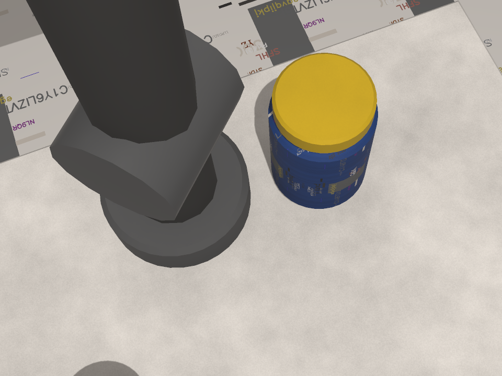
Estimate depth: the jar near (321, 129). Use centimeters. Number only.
41.8
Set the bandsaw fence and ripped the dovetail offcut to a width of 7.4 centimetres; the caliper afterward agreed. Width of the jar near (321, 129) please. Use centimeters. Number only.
6.2
